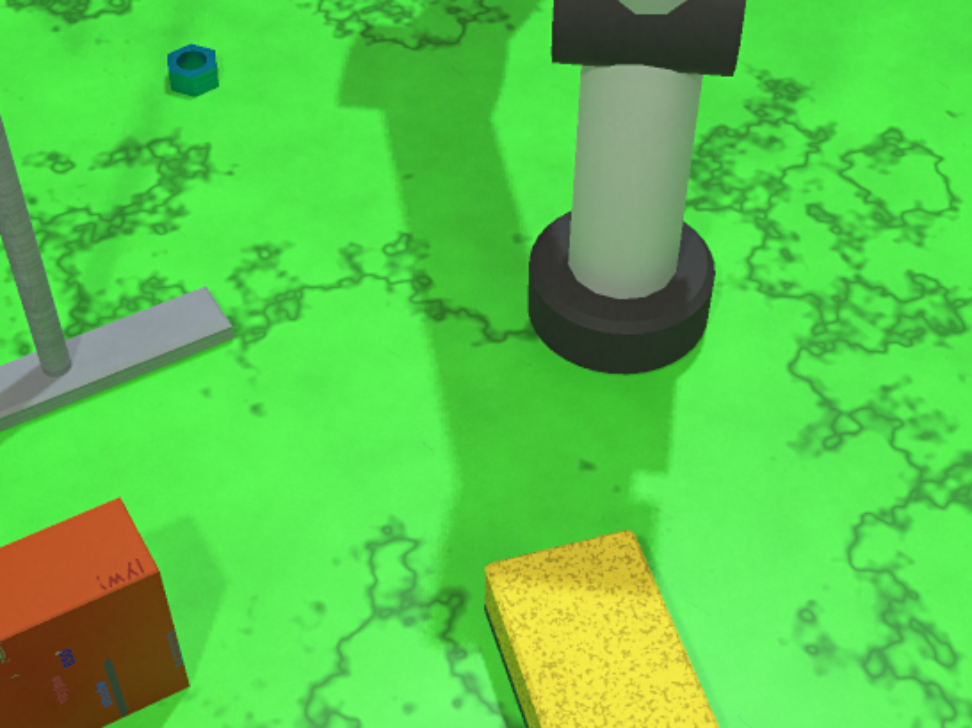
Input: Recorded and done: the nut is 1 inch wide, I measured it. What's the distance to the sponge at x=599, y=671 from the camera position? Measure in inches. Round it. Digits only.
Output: 24
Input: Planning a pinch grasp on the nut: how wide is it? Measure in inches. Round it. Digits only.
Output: 1
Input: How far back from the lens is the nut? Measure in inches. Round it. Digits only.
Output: 34
